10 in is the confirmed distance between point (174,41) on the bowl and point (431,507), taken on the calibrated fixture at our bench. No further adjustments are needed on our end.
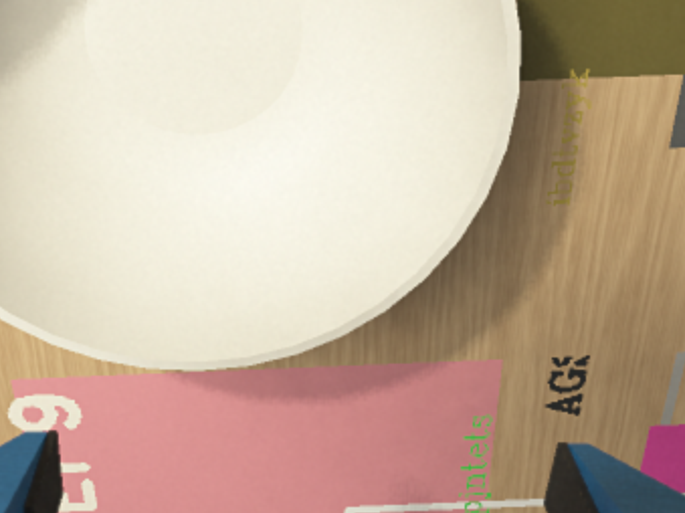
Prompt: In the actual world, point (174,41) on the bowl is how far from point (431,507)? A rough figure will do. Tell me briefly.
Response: Straight-line distance, point (174,41) on the bowl to point (431,507): 10 in.

